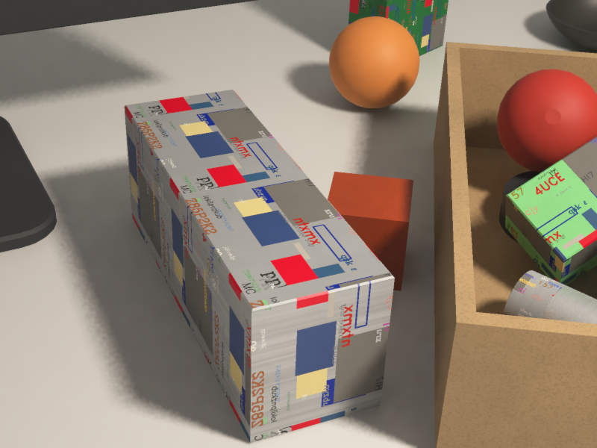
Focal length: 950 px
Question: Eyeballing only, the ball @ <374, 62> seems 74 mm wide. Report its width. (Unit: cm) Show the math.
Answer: Distance from the camera: about 68.7 cm
Endpoints: (329, 62), (419, 62)
Size in pixels = 419 - 329 = 90 px
Physical size = distance from the camera * size in pixels / focal length = 68.7 * 90 / 950 = 6.5 cm
